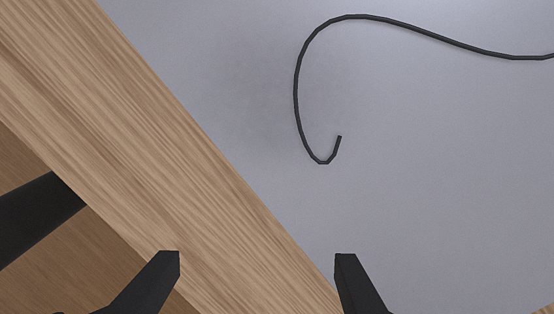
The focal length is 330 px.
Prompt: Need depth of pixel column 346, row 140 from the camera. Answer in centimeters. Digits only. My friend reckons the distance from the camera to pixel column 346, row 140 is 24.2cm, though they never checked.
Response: 28.5

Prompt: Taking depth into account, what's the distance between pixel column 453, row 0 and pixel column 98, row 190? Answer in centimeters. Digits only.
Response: 34

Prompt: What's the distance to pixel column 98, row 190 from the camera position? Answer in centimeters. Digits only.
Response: 30.5

